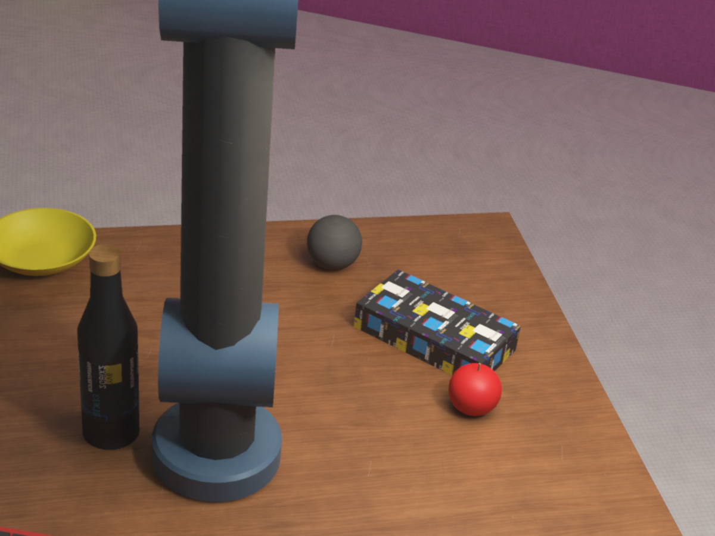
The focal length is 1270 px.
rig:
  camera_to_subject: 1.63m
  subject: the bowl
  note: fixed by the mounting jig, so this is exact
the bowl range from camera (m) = 1.63
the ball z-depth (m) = 1.59
